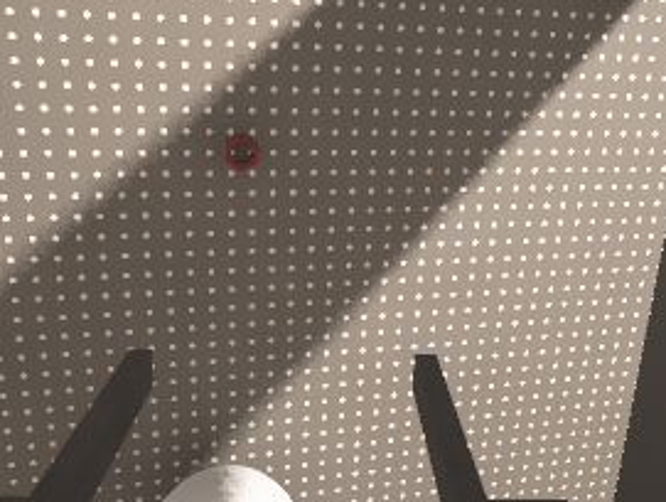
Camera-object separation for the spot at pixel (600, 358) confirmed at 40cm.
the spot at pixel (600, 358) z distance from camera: 40cm
